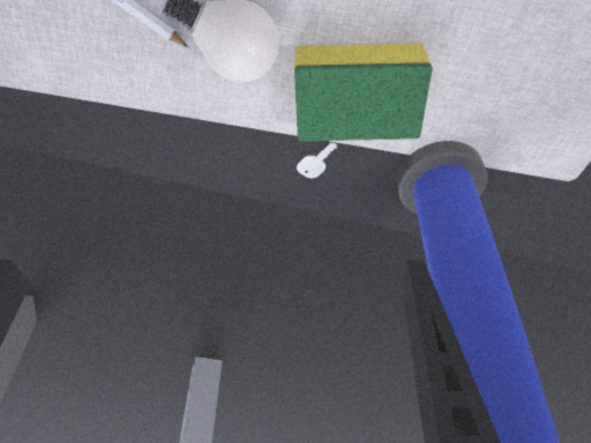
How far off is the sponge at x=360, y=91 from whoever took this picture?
38.8 centimetres.

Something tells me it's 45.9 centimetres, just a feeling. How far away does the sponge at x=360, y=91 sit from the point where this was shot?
38.8 centimetres.

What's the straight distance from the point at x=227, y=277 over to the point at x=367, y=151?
164 centimetres.

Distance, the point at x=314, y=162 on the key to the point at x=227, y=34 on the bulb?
17.7 centimetres.

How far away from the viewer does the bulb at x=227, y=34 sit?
34.3 centimetres.

